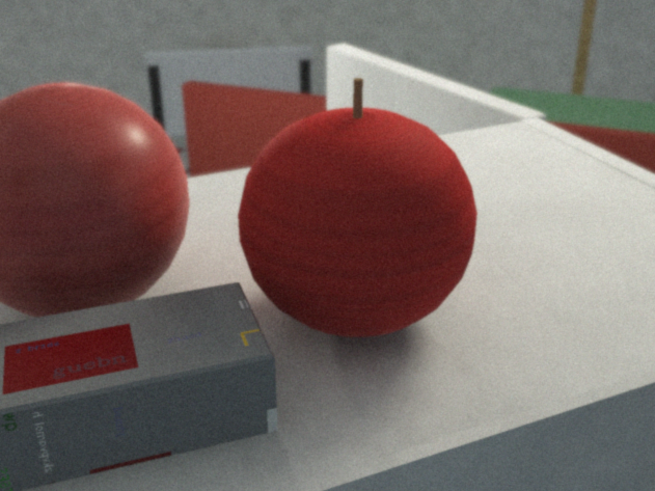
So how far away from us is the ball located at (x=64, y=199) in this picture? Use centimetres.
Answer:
~18.5 centimeters
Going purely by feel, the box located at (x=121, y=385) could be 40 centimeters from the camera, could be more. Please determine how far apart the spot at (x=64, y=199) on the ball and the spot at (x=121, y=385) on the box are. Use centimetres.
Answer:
~5 centimeters
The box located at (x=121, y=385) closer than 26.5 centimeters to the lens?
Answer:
yes
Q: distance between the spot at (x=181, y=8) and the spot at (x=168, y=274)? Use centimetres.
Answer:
~353.7 centimeters
